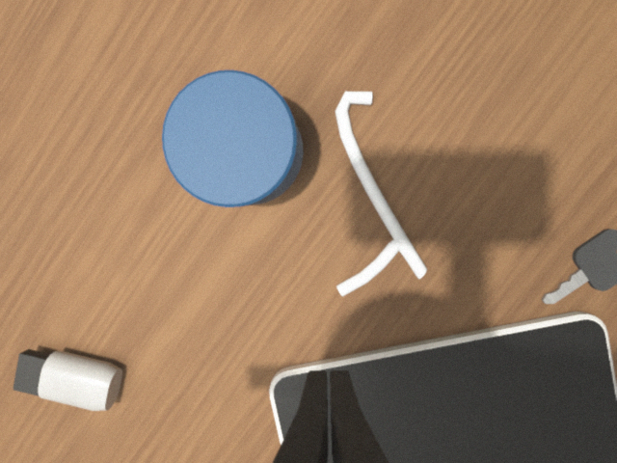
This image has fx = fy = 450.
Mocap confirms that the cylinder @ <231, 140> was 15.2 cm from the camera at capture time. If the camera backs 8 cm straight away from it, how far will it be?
That comes to 23.2 cm.
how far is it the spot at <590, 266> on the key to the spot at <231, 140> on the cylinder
15.8 cm
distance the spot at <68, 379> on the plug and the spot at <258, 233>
10.2 cm
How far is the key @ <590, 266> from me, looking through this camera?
That's 19.1 cm.
